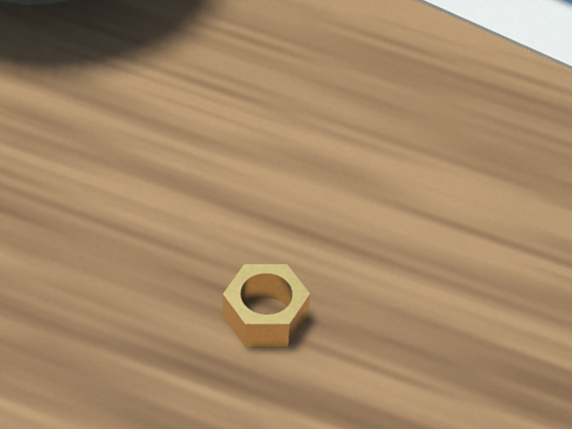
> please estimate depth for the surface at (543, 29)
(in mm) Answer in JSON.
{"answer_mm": 385}
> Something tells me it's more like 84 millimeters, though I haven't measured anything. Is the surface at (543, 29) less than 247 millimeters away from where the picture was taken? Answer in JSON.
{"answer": false}
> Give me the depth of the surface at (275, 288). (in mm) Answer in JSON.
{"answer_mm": 339}
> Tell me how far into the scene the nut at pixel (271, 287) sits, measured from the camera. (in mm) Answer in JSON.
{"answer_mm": 339}
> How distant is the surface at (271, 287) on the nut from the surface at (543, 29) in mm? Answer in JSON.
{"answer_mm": 85}
